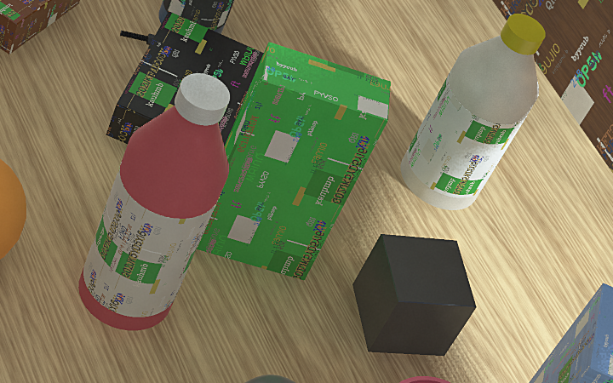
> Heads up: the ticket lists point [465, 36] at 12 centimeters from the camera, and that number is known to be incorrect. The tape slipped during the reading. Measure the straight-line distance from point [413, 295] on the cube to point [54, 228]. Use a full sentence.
The distance from point [413, 295] on the cube to point [54, 228] is 24.9 centimeters.
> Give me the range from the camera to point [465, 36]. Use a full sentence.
The depth of point [465, 36] is 131.9 centimeters.
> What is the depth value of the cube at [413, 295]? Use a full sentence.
Seen from the camera, the cube at [413, 295] lies at a depth of 100.2 centimeters.
